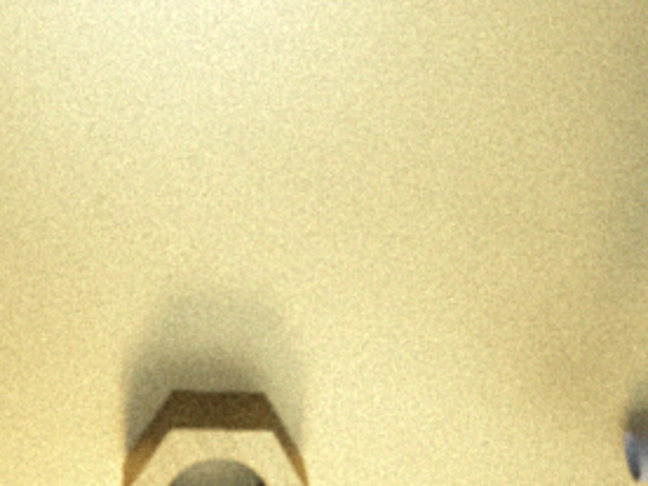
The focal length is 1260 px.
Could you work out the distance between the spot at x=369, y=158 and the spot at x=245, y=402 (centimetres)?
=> 2.6 cm
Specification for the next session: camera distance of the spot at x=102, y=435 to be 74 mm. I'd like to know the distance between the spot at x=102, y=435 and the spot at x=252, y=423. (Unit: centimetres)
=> 1.7 cm
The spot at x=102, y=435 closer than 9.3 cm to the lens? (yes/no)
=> no
